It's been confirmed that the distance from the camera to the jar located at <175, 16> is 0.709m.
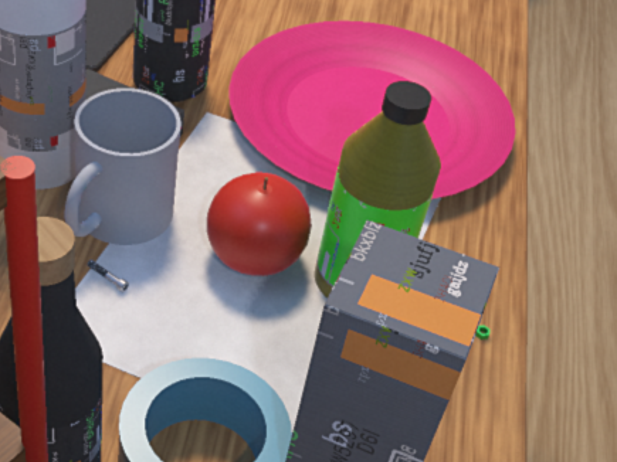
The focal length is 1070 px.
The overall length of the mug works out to 0.095m.
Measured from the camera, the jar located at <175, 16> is 0.709m away.
